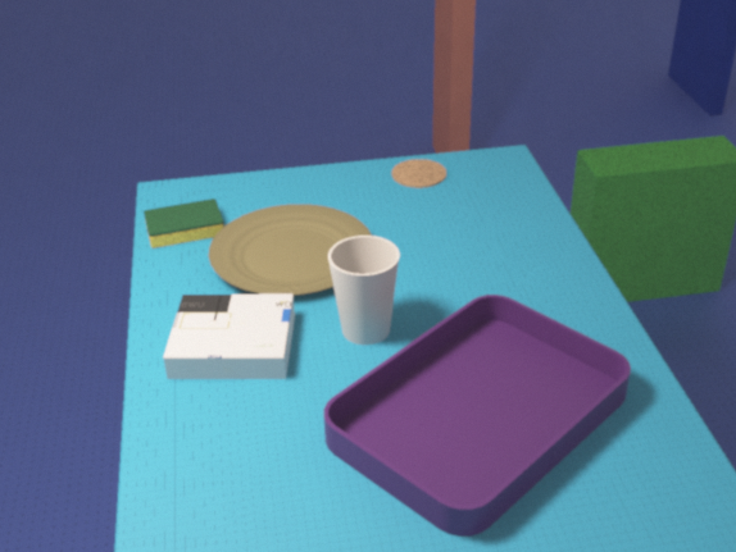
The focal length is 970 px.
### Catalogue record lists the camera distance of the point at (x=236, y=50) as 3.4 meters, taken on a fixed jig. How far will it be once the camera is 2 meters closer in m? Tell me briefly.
Going by the figure you gave, it's 1.4 meters.

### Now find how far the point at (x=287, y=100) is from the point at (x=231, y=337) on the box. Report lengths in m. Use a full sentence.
The Euclidean distance from the point at (x=231, y=337) on the box to the point at (x=287, y=100) measures 2.185 meters.

